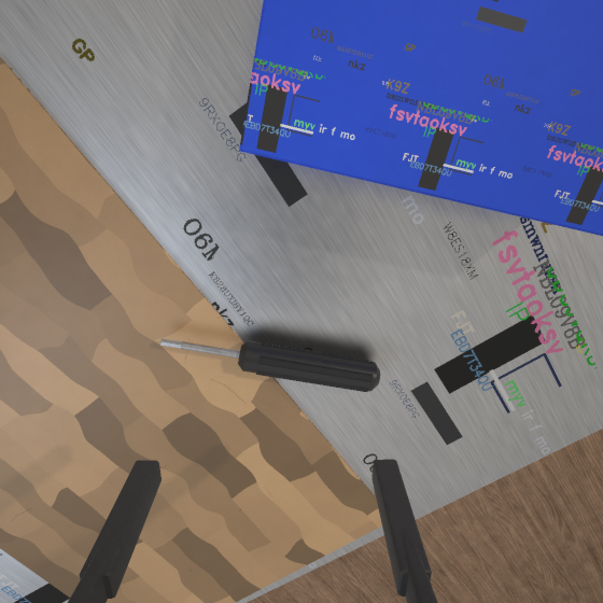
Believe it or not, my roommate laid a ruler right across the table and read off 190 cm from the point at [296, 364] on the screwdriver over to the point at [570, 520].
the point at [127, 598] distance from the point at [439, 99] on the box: 35.8 cm
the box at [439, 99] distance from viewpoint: 13.5 cm
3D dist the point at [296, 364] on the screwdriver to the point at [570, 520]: 190 cm
